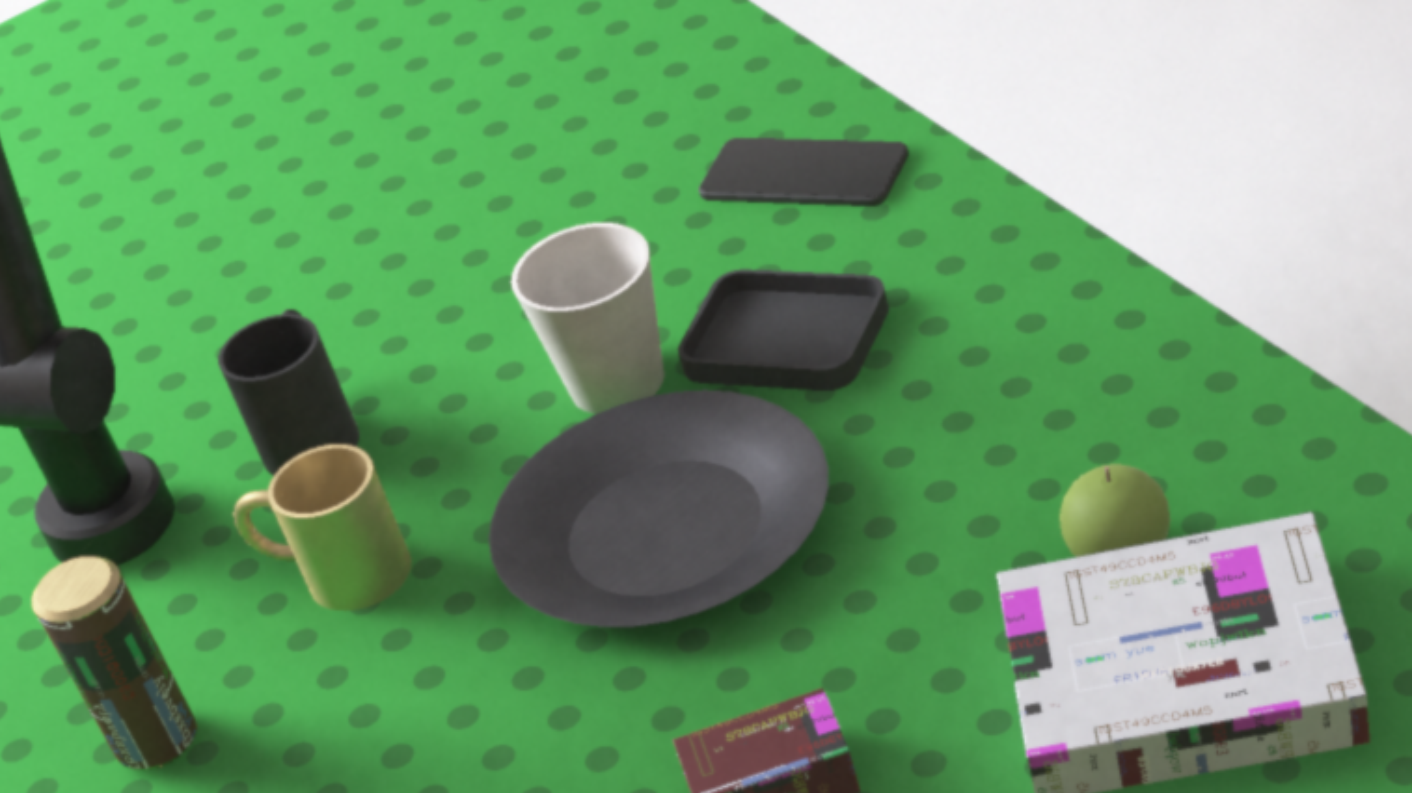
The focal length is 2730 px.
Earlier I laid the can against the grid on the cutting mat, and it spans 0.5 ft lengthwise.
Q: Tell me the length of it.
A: 0.5 ft
